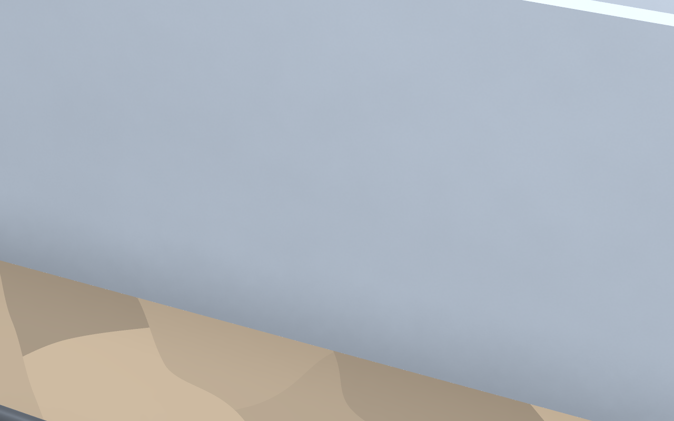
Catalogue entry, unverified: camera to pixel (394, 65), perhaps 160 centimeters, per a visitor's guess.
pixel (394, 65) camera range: 49.2 centimeters
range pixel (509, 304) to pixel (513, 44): 10.8 centimeters
